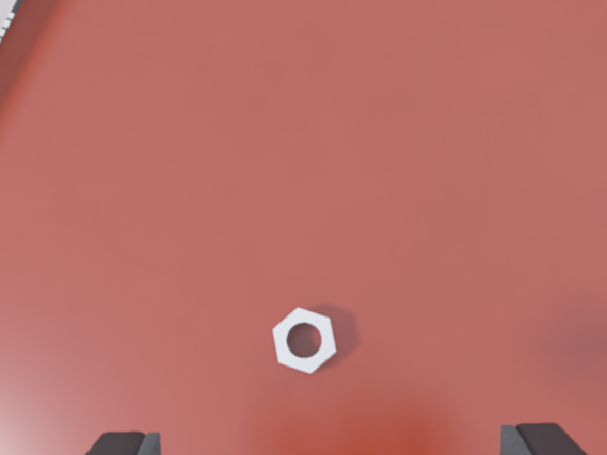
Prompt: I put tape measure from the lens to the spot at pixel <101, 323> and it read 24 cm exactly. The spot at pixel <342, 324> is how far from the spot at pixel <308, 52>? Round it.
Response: About 9 cm.

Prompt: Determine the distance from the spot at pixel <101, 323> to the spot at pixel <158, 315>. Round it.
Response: About 2 cm.

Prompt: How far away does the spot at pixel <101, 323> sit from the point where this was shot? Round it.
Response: 24 cm.

